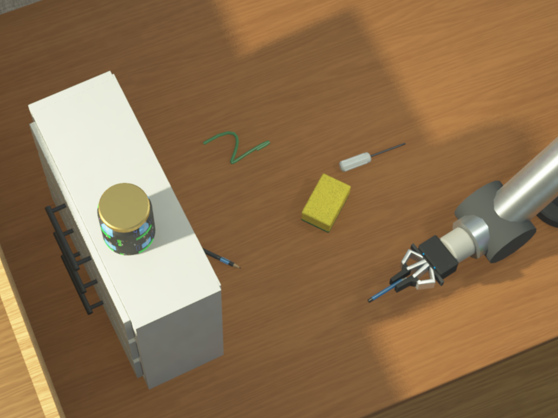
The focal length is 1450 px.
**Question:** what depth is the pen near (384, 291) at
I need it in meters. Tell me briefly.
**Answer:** The pen near (384, 291) sits 2.7 meters from the camera.

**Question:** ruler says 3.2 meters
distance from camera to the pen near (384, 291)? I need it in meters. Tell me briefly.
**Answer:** The pen near (384, 291) is at a depth of 3.2 meters.

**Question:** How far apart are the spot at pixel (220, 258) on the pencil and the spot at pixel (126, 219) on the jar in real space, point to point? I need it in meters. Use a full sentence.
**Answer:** As the crow flies, the spot at pixel (220, 258) on the pencil to the spot at pixel (126, 219) on the jar is 0.6 meters.

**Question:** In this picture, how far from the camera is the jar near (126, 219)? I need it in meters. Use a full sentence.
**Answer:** Seen from the camera, the jar near (126, 219) lies at a depth of 2.8 meters.

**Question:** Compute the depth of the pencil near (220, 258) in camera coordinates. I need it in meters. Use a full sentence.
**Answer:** Seen from the camera, the pencil near (220, 258) lies at a depth of 3.4 meters.

